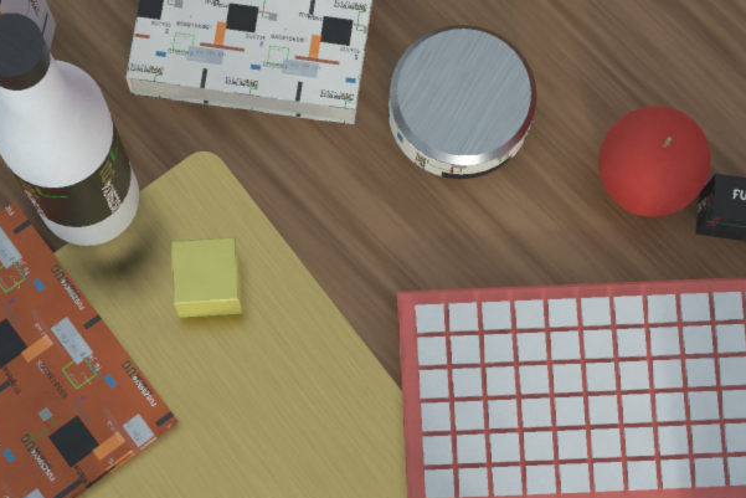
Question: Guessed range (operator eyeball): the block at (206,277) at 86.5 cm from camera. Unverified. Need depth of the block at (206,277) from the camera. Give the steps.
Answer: True span ≈ 3.7 cm
Edge pixels: (173, 279), (239, 275)
Span in the image = √((239 − 173)² + (279 − 275)²) = 66 px
Focal length ≈ 1530 px
Depth = focal length × true span / span in the image = 1530 × 3.7 / 66 = 85.8 cm
